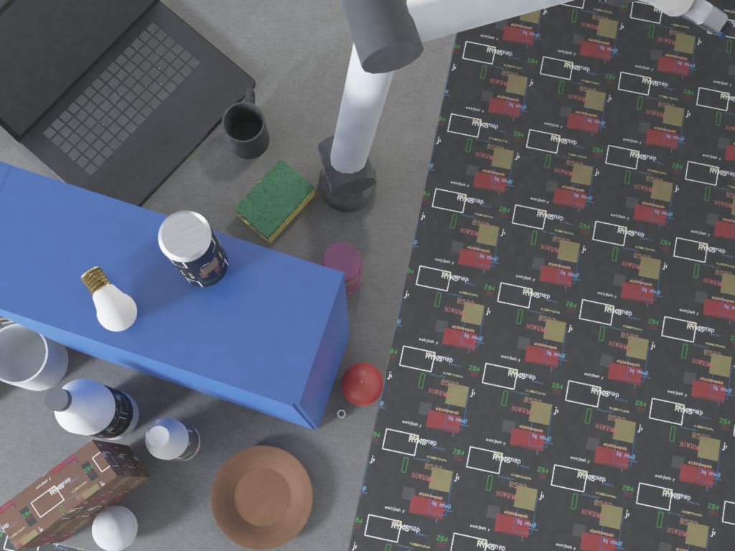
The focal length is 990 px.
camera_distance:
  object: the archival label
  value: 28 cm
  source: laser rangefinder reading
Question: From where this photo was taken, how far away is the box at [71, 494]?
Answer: 131.6 cm

